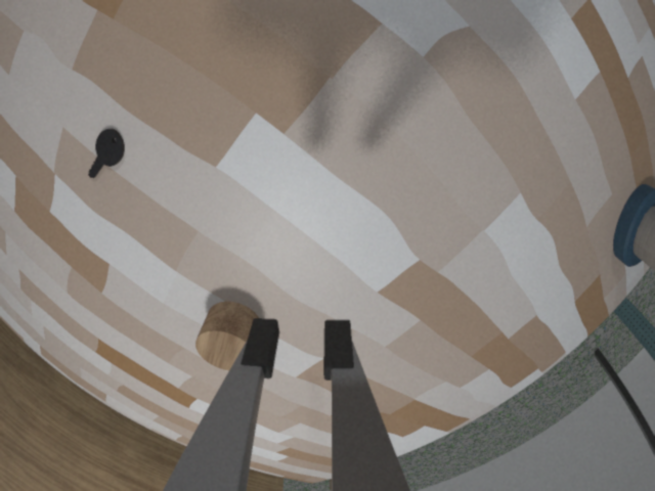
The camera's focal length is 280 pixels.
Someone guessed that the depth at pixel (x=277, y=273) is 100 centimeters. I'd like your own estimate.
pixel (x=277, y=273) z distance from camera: 19.1 centimeters
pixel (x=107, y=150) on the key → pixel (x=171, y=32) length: 8.6 centimeters
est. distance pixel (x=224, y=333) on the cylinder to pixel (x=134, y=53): 19.1 centimeters
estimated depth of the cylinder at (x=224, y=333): 17.6 centimeters
